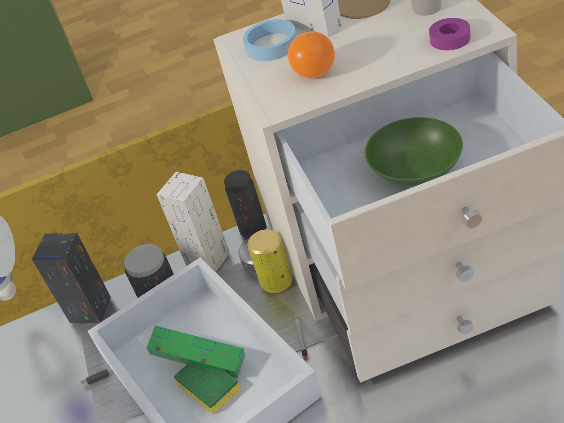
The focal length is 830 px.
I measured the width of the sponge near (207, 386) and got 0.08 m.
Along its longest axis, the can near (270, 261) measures 0.16 m.
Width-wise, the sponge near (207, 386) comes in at 0.08 m.
